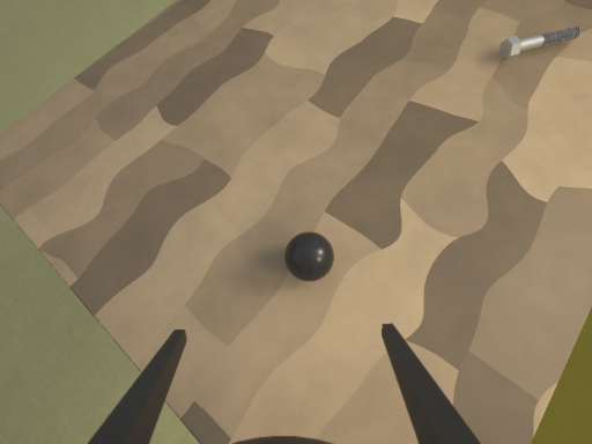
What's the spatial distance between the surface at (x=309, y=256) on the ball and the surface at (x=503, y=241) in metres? 0.162 m
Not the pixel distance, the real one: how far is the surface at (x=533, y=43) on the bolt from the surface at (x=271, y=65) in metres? 0.287 m
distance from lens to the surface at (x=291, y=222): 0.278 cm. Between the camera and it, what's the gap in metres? Roughly 0.278 m. The 0.278 cm figure must have the wrong number or unit.
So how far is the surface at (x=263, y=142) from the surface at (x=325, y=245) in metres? 0.152 m
